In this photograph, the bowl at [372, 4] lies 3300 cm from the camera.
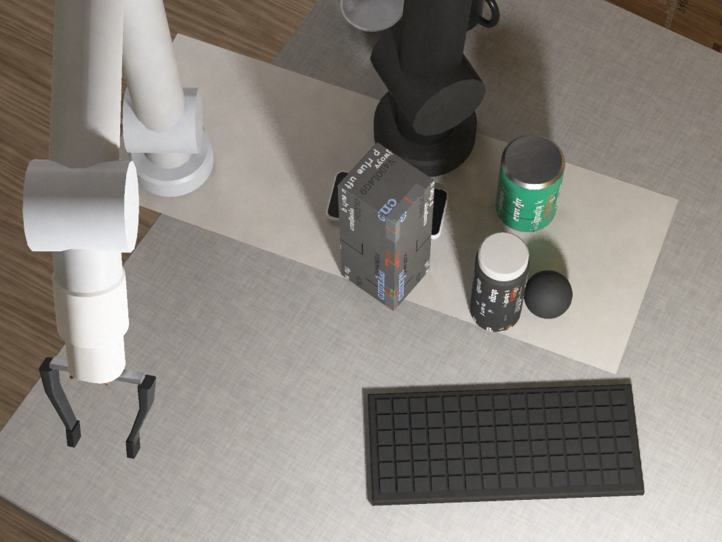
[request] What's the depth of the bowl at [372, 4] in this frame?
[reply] I think there's been a mix-up: it looks like 210 cm, not 3300 cm.
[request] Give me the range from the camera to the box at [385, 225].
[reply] Approx. 173 cm
